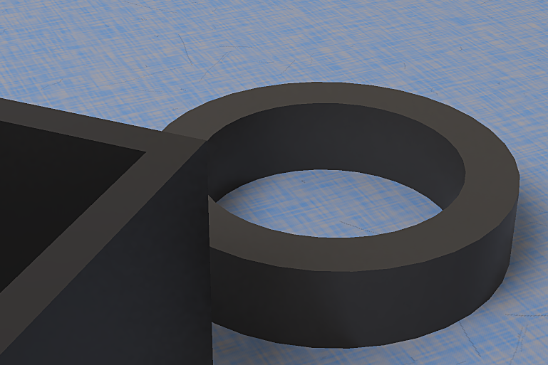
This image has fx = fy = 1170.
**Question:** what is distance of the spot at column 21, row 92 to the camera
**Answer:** Around 42.1cm

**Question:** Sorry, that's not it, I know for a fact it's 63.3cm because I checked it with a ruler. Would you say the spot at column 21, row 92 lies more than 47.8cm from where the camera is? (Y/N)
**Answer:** Y

